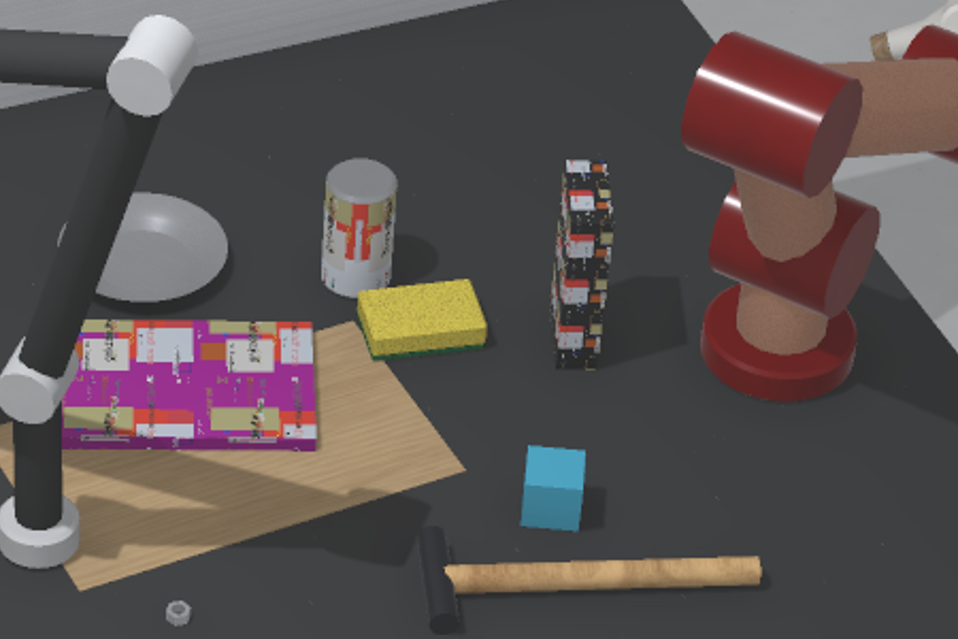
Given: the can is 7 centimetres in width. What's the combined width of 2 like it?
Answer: 14 centimetres
